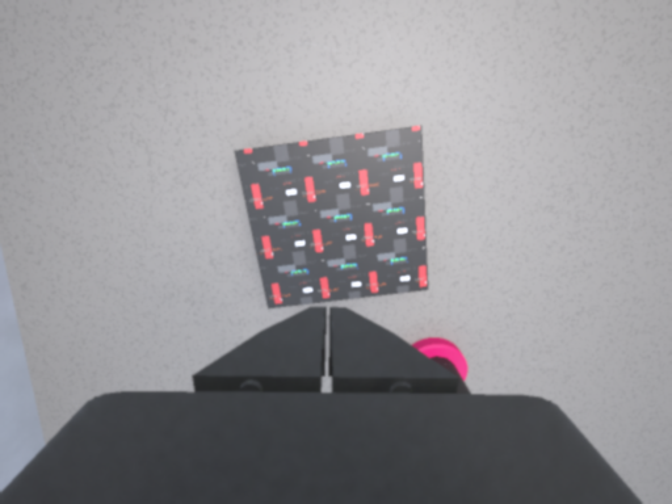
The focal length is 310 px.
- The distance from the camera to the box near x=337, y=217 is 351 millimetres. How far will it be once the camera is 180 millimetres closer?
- That comes to 171 millimetres.
